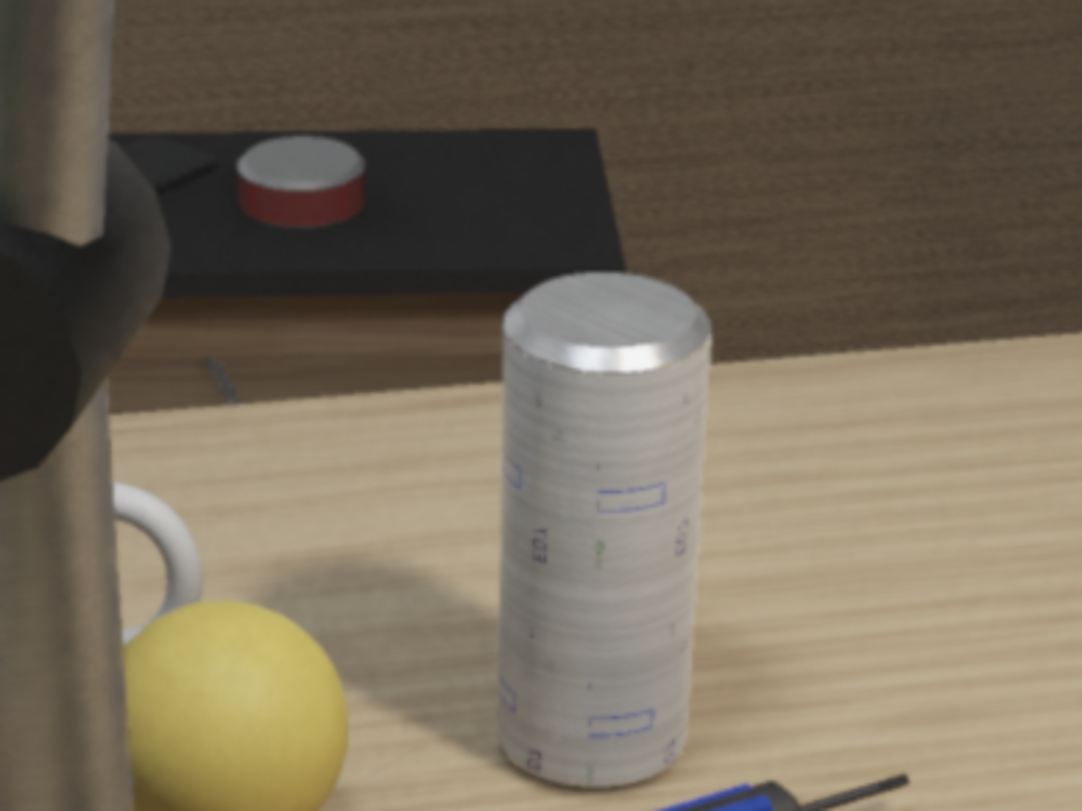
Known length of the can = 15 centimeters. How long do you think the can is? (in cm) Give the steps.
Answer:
Physical span ~ 15.0 cm (as stated)
Answer: 15.0 cm
